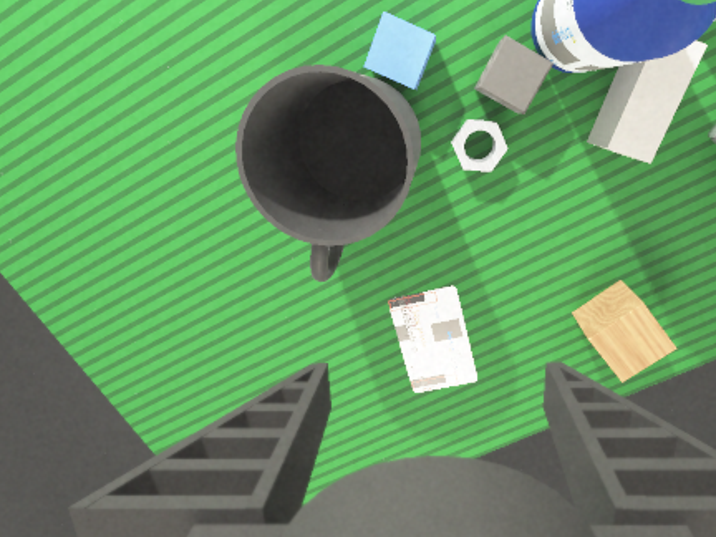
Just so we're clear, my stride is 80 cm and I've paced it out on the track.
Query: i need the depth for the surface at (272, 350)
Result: Roughly 40 cm
